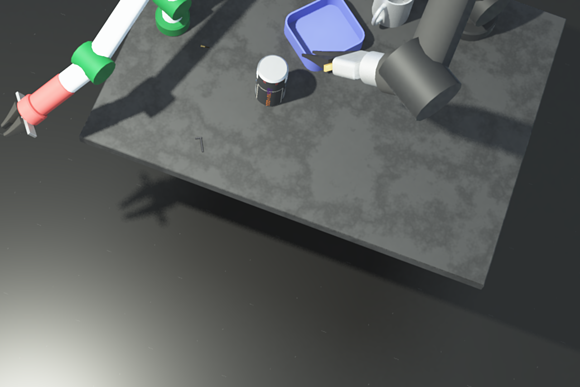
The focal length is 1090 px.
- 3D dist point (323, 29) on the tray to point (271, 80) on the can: 0.26 meters
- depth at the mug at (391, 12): 2.43 meters
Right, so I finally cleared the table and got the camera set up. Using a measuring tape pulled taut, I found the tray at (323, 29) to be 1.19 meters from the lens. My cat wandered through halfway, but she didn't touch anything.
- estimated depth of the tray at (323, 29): 1.19 meters
